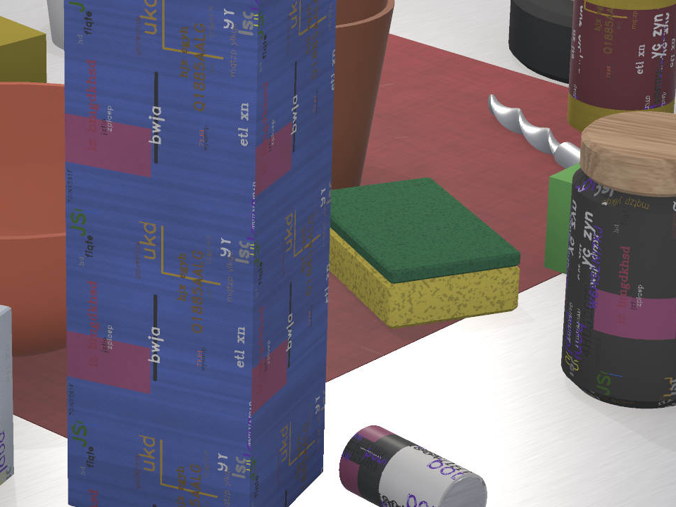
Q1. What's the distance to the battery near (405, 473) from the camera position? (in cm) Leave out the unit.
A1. 107.8

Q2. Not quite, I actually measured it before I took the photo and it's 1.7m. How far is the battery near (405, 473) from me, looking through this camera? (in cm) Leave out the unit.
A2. 170

